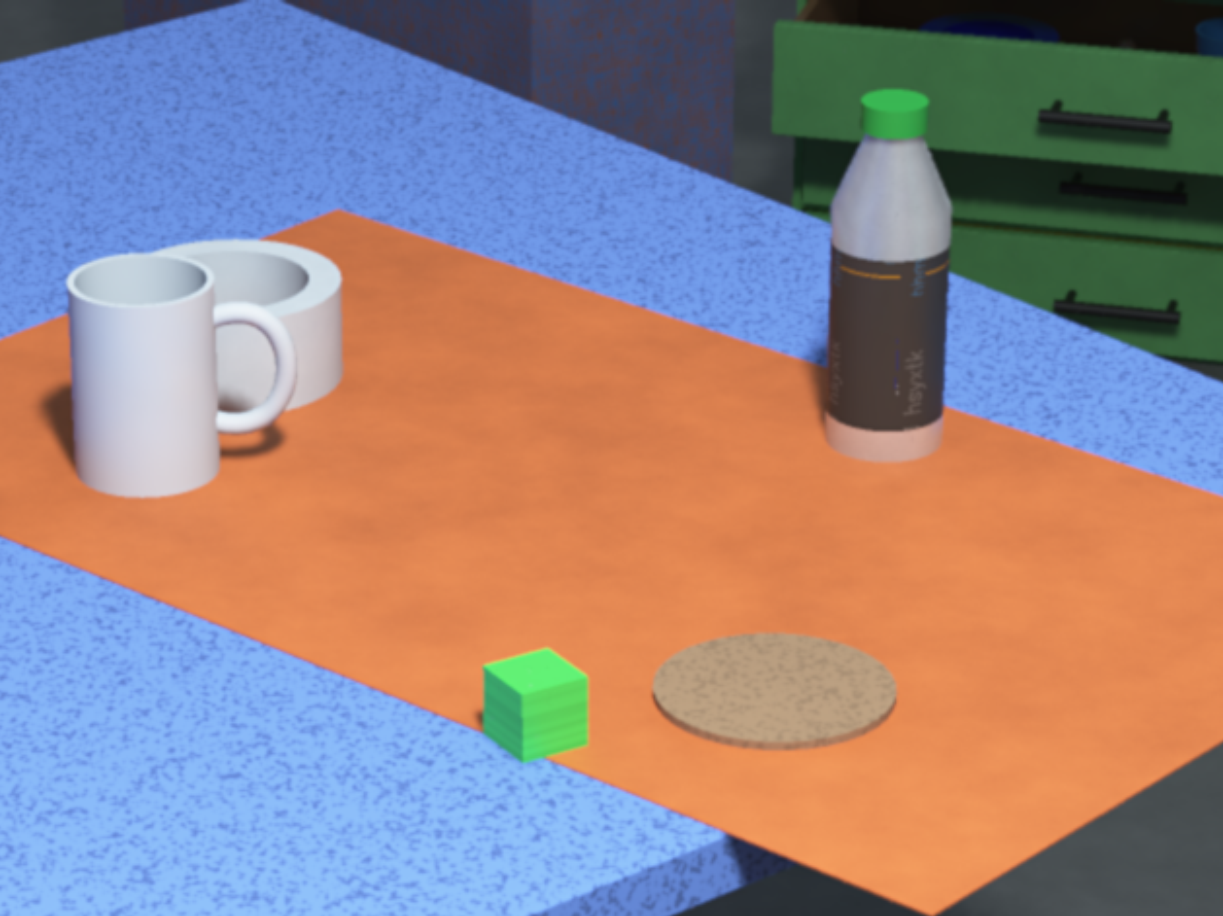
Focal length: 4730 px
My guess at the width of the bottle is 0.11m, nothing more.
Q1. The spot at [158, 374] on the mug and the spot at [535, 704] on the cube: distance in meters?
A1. My estimate is 0.31m.

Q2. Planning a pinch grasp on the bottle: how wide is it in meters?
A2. Maybe 0.05m.

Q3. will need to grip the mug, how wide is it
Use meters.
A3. Somewhere near 0.1m.

